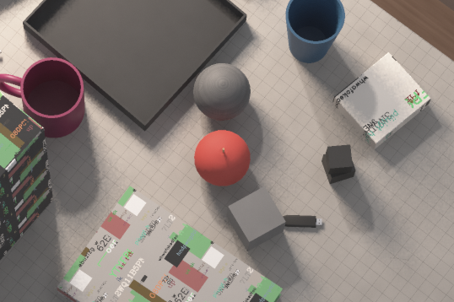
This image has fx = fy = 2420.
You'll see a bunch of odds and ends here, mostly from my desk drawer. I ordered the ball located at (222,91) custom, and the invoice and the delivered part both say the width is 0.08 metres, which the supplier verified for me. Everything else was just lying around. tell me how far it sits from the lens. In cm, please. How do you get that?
Actual span = 8.0 cm, as given
Edge pixels: (193, 91), (250, 91)
Span in pixels = 250 - 193 = 57 px
Depth = focal length * actual span / span in pixels = 2420 * 8.0 / 57 = 339.6 cm
